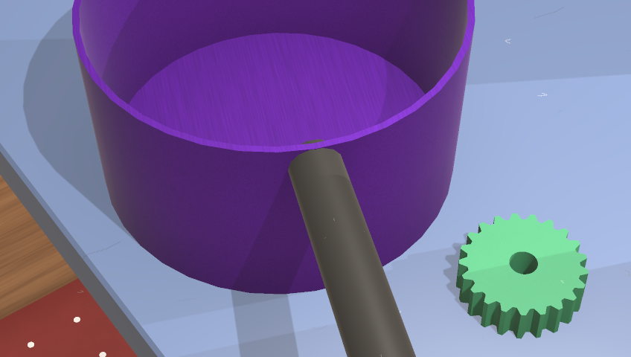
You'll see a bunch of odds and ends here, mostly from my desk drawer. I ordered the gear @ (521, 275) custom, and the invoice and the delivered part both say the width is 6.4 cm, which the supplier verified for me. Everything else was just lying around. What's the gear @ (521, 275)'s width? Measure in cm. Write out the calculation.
Real size = 6.4 cm, as given
No estimate is needed, so the answer is 6.4 cm.
